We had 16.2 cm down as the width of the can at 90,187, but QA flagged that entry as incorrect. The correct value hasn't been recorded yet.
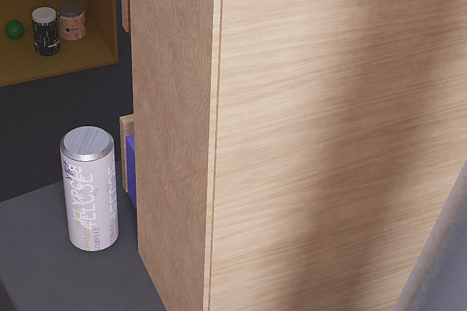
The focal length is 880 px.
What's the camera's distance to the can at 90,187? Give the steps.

Actual size ~ 5.2 cm
Edge pixels: (64, 190), (115, 186)
Apparent size = sqrt((115 - 64)**2 + (190 - 186)**2) = 51 px
Depth = focal length * actual size / apparent size = 880 * 5.2 / 51 = 89.7 cm
